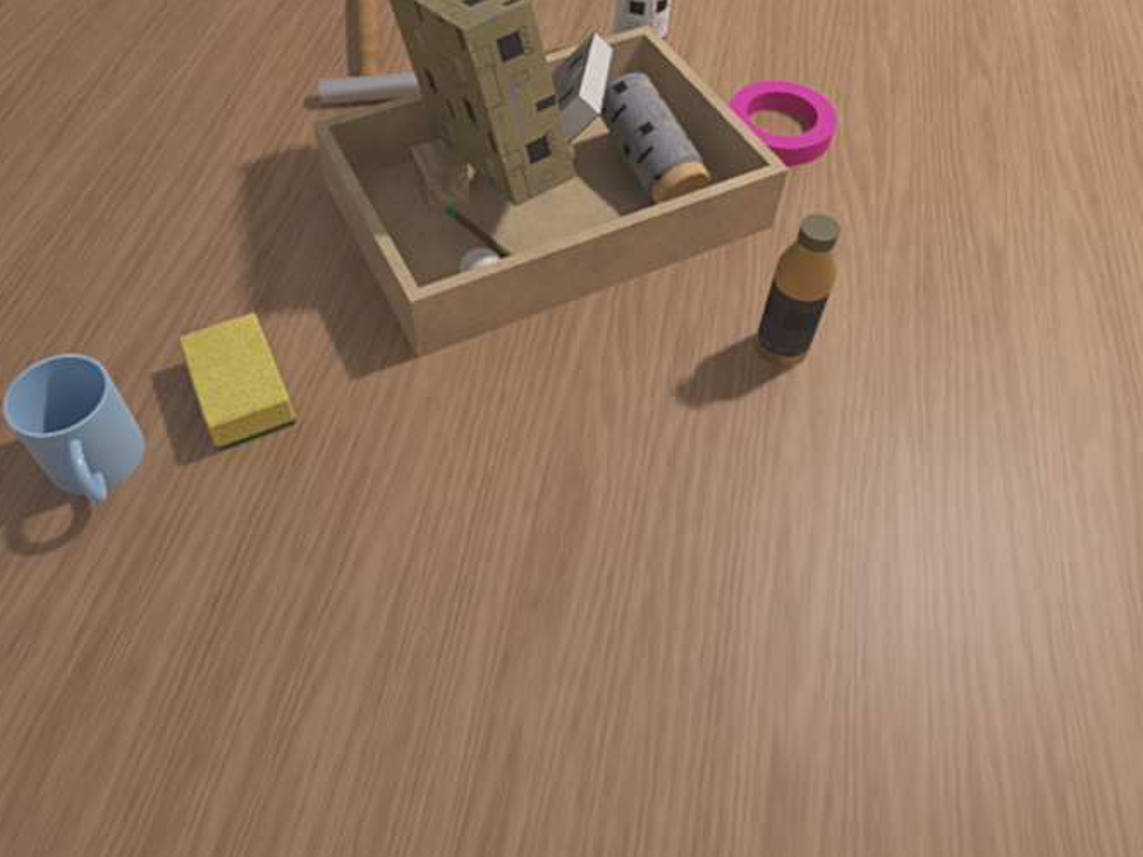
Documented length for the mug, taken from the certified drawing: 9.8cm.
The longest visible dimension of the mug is 9.8cm.
